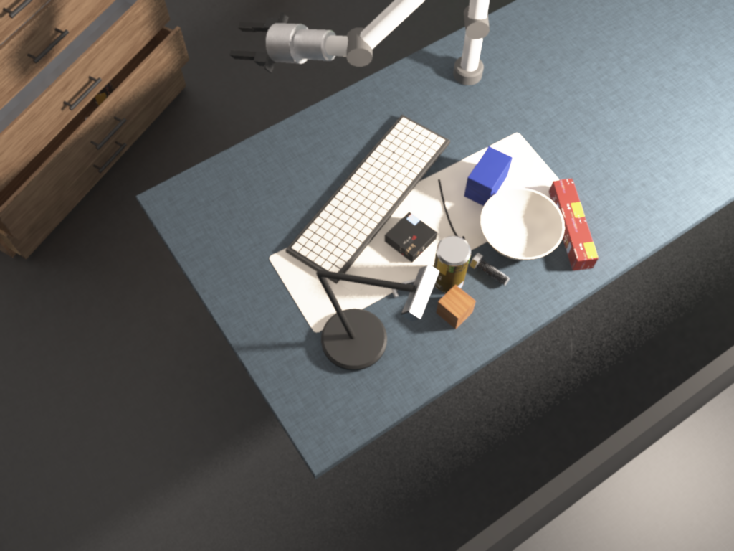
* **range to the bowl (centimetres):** 162
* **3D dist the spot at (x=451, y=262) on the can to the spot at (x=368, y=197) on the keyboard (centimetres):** 29
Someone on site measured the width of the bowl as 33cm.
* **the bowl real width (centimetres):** 33
